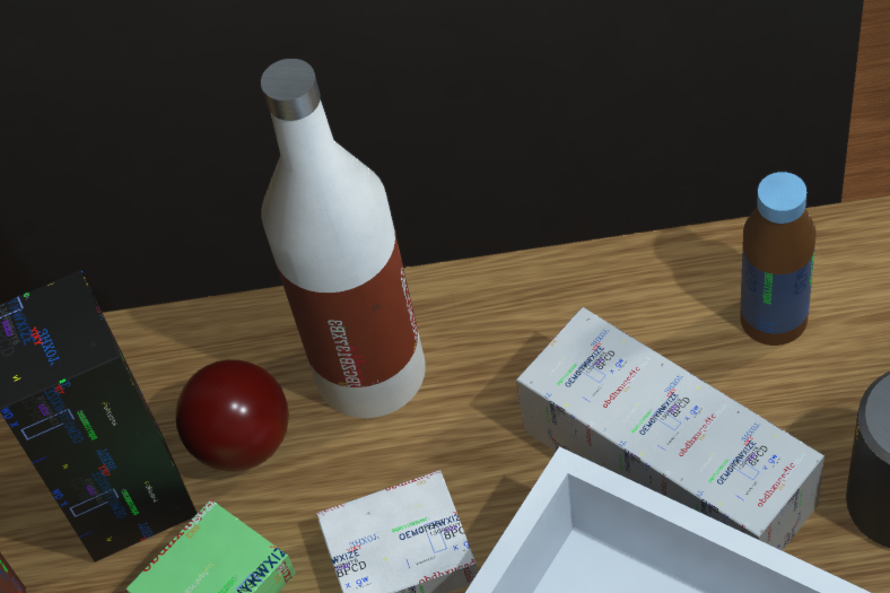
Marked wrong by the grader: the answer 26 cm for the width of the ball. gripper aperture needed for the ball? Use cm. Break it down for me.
Distance from the camera ≈ 119.8 cm
Endpoints: (175, 415), (288, 415)
Apparent size = 288 - 175 = 113 px
Focal length ≈ 1850 px
Actual size = distance from the camera * apparent size / focal length = 119.8 * 113 / 1850 = 7.3 cm
